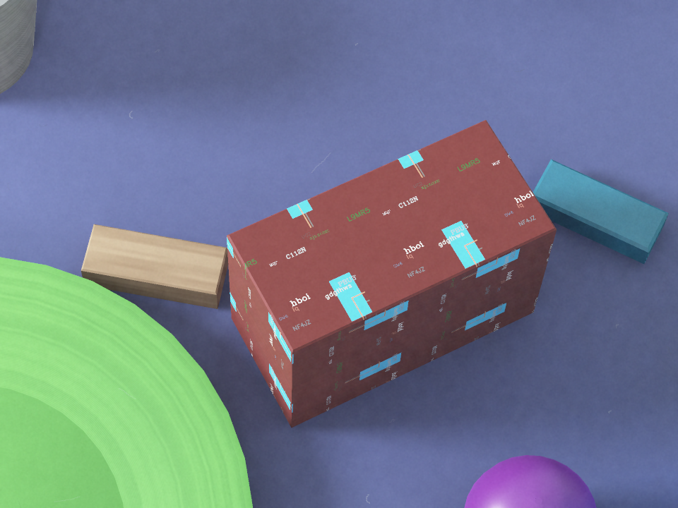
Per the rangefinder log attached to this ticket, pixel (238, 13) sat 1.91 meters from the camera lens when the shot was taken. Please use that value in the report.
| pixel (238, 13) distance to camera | 1.91 meters |
